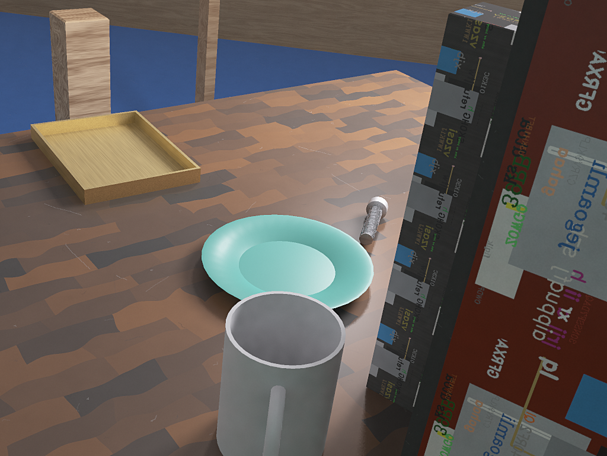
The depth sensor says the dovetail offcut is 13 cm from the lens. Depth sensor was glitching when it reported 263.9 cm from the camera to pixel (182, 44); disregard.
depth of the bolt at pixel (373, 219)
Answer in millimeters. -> 826
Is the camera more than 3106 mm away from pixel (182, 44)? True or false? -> True.
